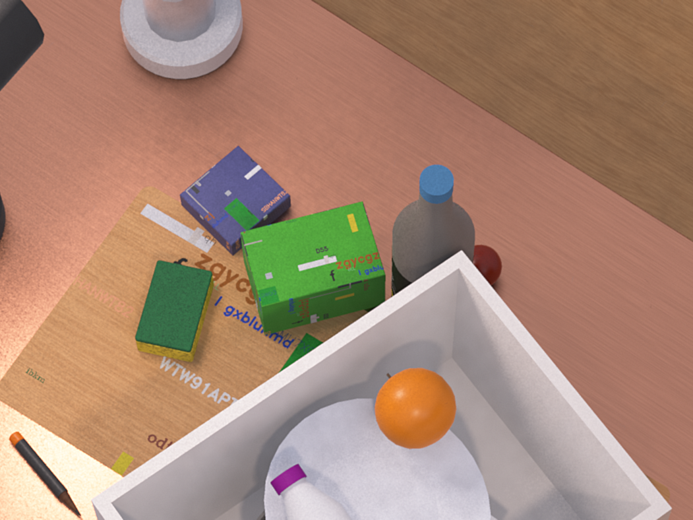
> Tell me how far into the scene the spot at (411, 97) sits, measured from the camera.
2.56 m
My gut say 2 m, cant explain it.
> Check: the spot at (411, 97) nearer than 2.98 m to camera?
yes
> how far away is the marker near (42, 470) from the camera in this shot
2.39 m
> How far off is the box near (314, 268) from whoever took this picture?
2.4 m
